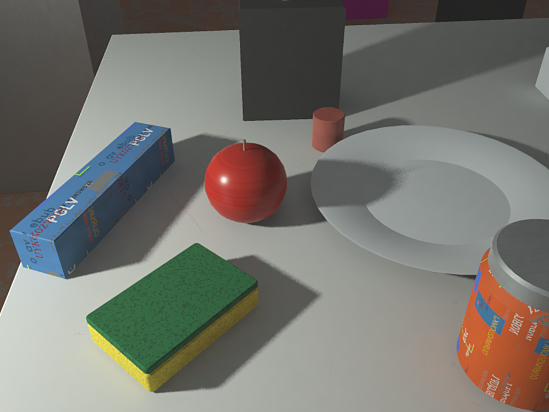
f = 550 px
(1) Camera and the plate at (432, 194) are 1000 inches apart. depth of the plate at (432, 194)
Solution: That 1000 inches doesn't fit this picture. I'd estimate 21.2 inches.
